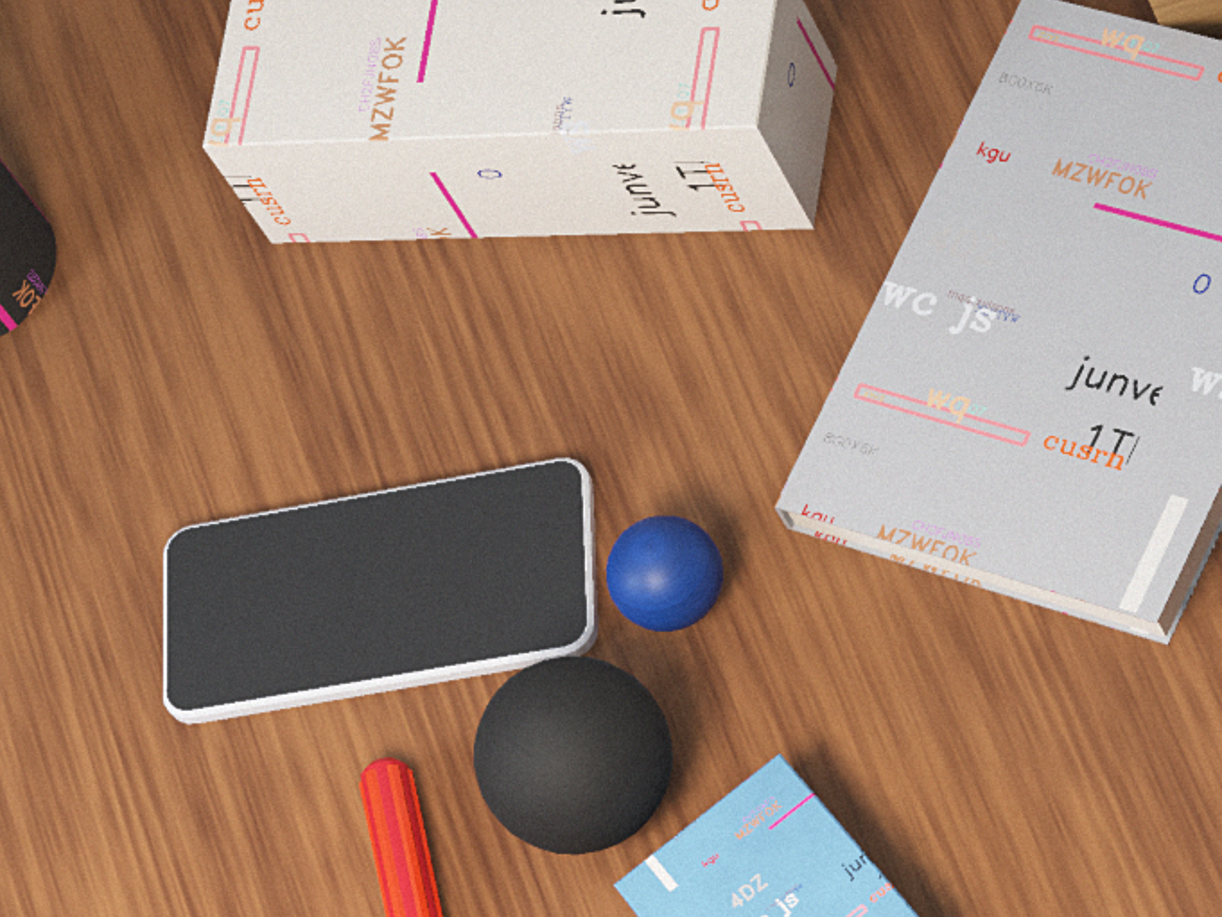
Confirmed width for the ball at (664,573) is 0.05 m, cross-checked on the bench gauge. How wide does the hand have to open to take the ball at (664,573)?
0.05 m wide.
